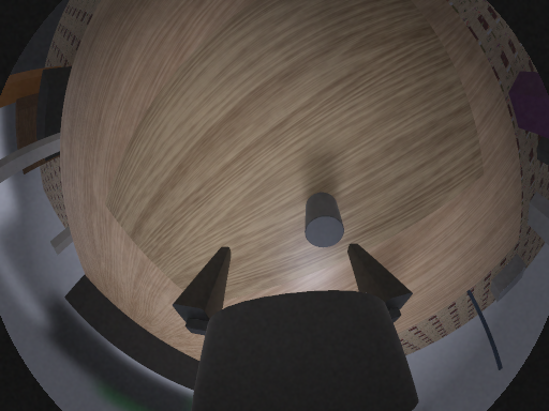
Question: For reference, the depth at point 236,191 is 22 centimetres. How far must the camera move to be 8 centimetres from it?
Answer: 14 centimetres

